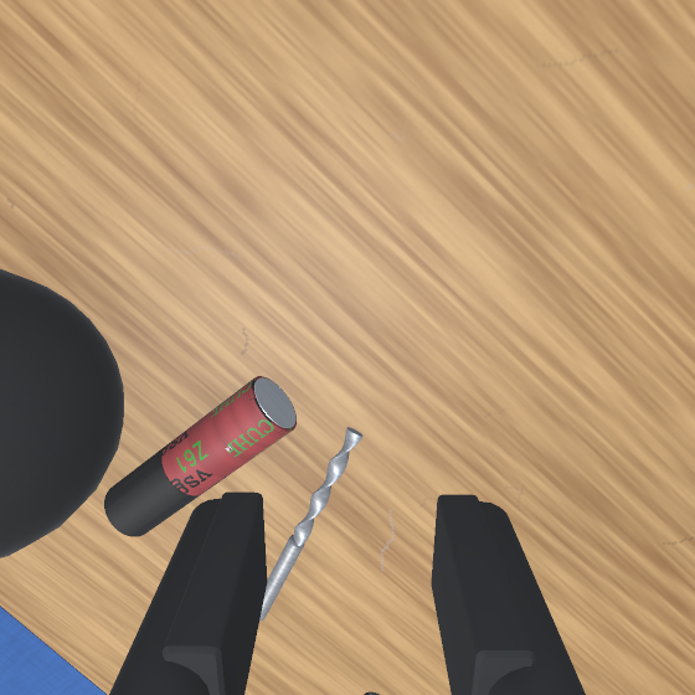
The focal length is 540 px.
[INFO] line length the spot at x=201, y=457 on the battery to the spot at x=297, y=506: 0.031 m
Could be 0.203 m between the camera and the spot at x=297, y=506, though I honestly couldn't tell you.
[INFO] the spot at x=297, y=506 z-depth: 0.134 m
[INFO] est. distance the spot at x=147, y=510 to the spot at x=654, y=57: 0.136 m
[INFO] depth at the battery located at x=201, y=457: 0.116 m
